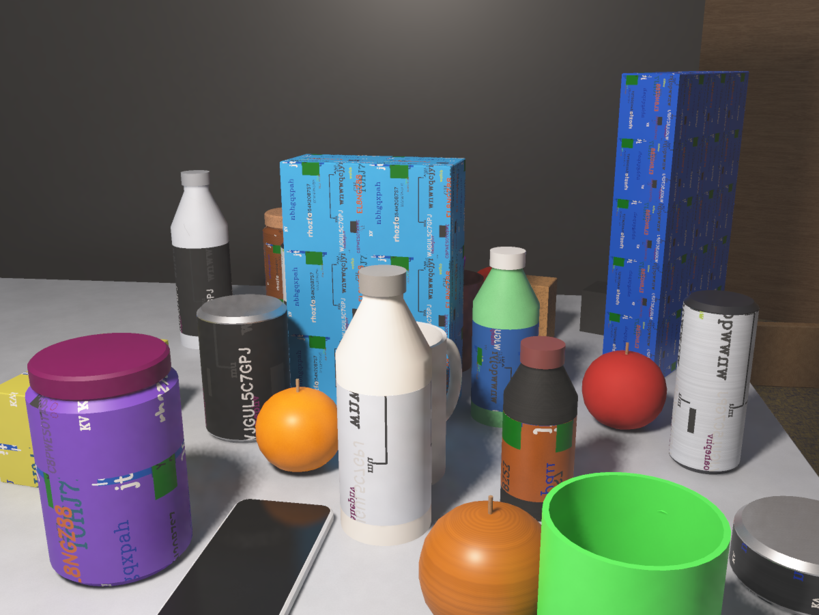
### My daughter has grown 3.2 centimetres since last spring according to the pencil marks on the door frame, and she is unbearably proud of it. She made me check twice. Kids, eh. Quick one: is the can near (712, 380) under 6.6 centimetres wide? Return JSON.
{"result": true}

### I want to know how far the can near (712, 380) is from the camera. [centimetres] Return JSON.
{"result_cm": 59.8}

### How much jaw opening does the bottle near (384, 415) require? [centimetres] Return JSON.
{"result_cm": 6}

